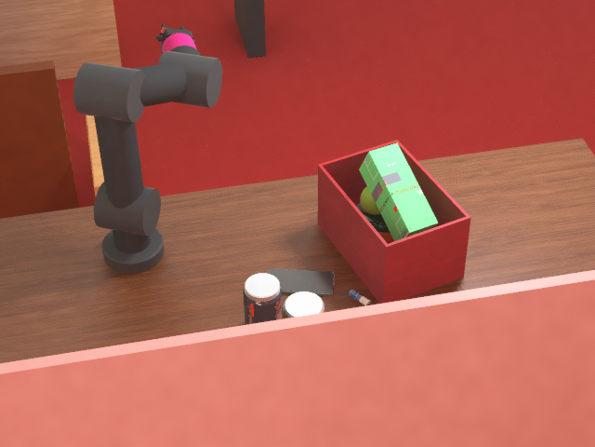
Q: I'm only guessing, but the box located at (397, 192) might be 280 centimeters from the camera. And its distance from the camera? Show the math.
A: Actual size ~ 19.7 cm
Edges: (375, 150), (417, 233)
Size in pixels = sqrt((417 - 375)**2 + (233 - 150)**2) = 93 px
Focal length ~ 1120 px
Depth = focal length * actual size / size in pixels = 1120 * 19.7 / 93 = 237.2 cm
